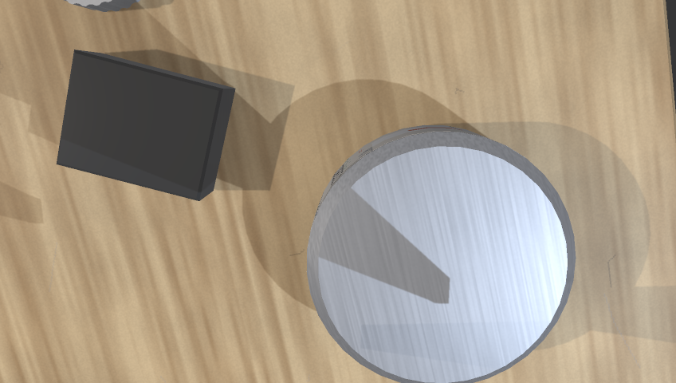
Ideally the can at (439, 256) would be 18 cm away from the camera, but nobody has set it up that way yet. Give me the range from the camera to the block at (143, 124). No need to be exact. 18 cm
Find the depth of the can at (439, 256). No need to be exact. 17 cm
